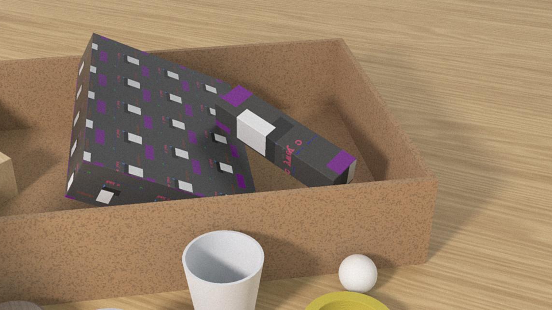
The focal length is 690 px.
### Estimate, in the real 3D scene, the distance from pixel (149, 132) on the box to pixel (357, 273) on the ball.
28.8 centimeters

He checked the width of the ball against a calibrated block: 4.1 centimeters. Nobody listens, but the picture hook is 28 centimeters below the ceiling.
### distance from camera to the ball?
76 centimeters

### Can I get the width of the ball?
4.1 centimeters

